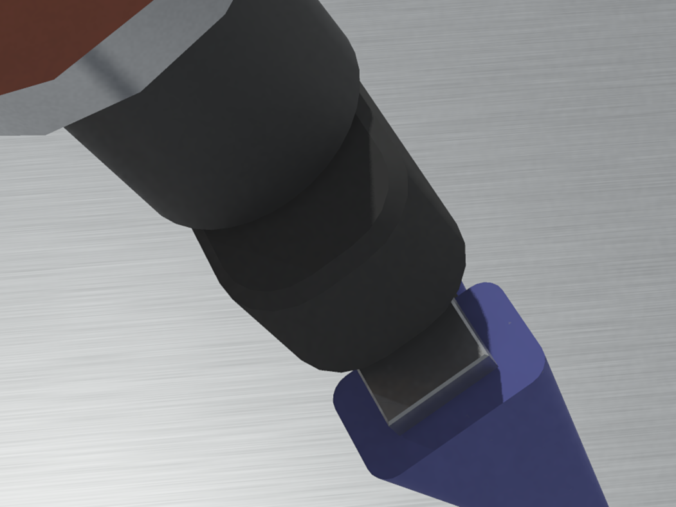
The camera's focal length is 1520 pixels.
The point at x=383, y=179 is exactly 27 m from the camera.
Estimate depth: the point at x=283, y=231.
I'd say 27.2 centimeters.
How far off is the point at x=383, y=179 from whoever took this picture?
About 26.8 centimeters, going by the photo. Is 27 m a typo?
